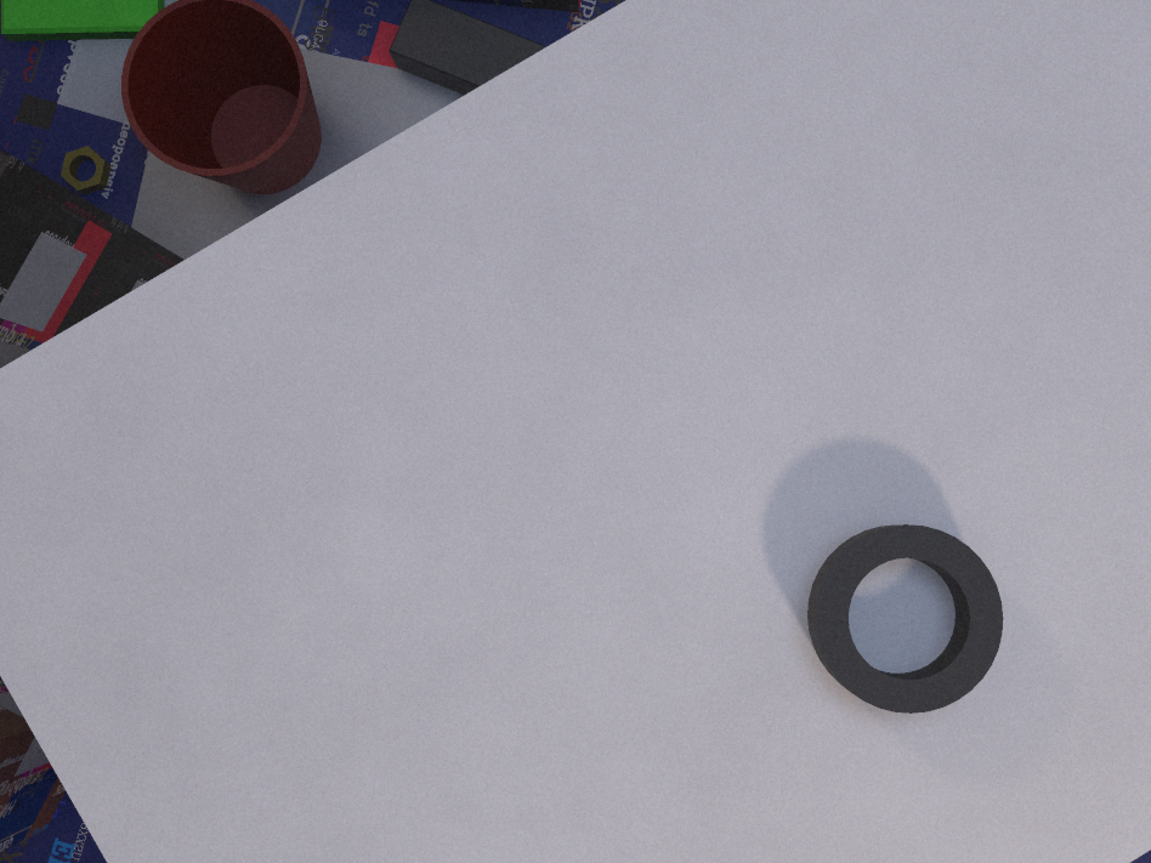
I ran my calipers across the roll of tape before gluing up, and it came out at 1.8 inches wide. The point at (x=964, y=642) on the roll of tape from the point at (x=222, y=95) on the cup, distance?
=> Straight line: 17.5 inches.
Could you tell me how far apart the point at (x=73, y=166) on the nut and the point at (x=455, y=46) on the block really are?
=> 6.9 inches
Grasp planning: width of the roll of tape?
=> Using the given value, 1.8 inches.
